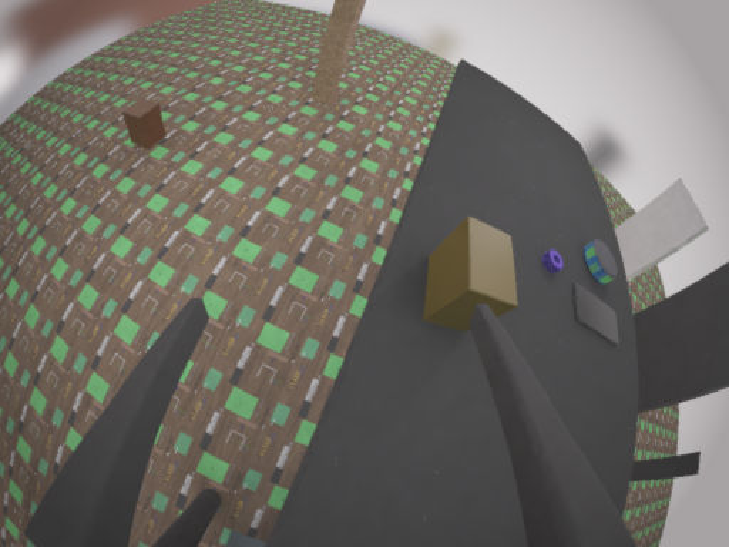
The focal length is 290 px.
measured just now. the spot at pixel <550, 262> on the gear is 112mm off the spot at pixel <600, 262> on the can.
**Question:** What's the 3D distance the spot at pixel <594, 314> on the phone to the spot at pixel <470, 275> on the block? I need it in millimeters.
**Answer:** I get 247mm.

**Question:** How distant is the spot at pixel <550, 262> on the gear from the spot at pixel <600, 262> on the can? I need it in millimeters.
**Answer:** 112mm

